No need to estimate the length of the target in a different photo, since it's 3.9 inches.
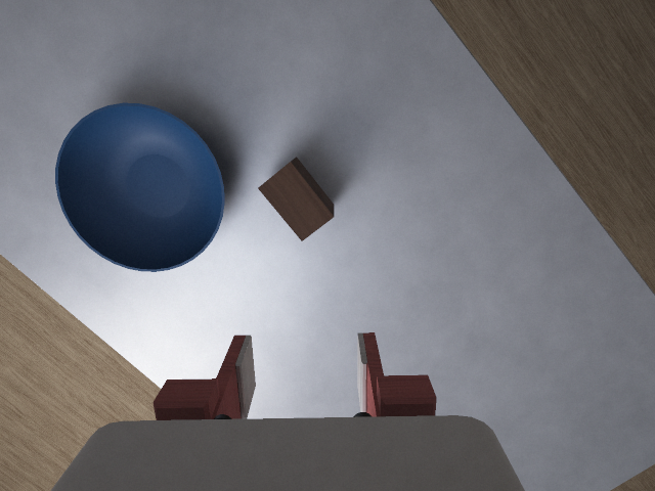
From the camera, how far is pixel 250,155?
The camera is 18.6 inches from pixel 250,155.
